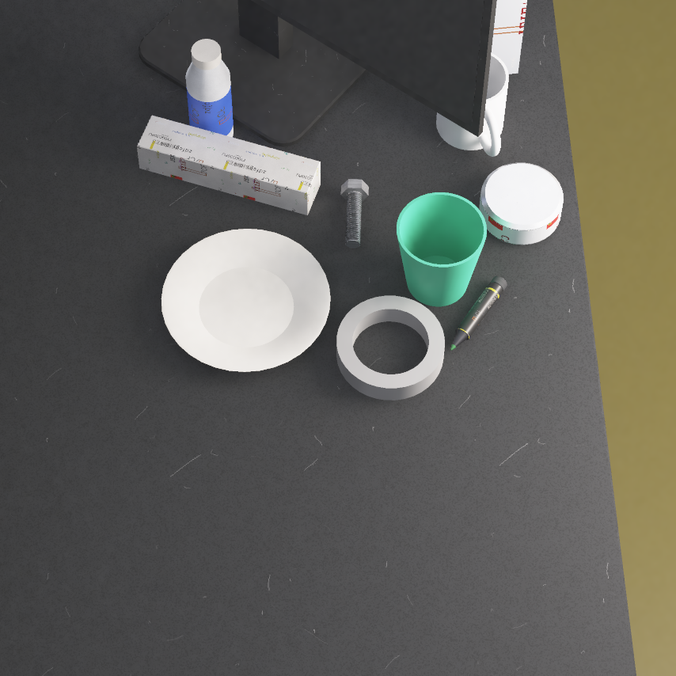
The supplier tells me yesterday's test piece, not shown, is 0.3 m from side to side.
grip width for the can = 0.08 m
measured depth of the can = 2.17 m
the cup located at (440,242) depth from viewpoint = 2.16 m
